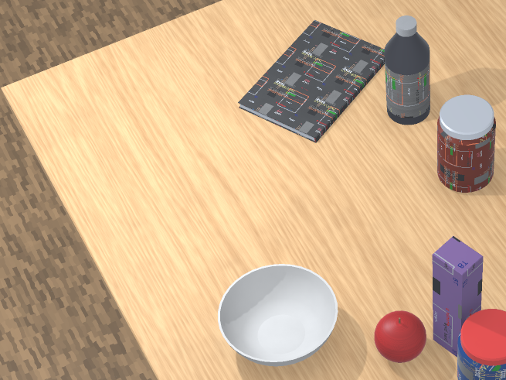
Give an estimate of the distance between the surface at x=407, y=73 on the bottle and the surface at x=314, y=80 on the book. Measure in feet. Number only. 0.6
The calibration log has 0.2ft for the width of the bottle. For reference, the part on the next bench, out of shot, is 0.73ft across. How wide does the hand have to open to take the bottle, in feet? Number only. 0.2
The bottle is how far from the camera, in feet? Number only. 6.2
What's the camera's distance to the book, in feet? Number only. 6.7
